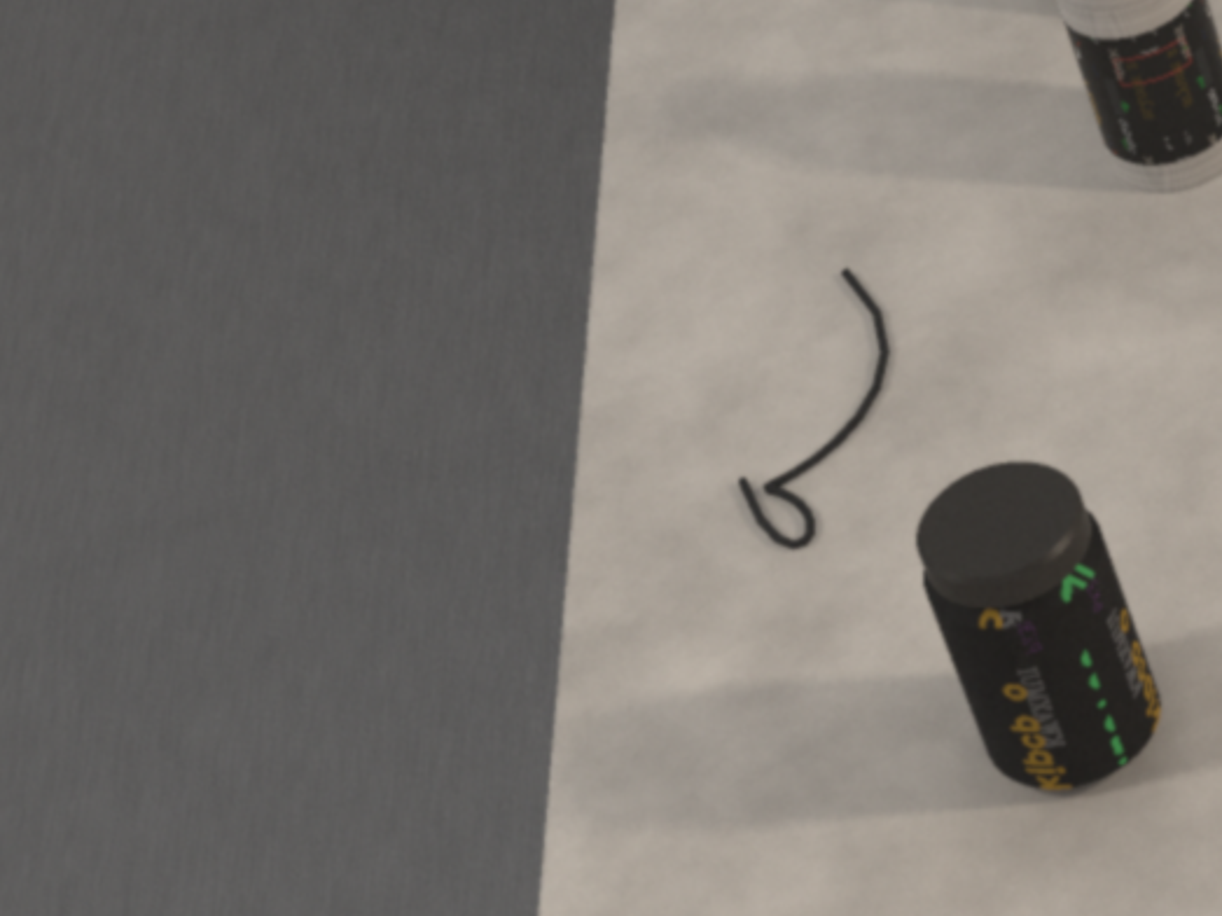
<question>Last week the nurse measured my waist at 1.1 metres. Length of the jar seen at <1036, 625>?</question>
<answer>0.12 metres</answer>
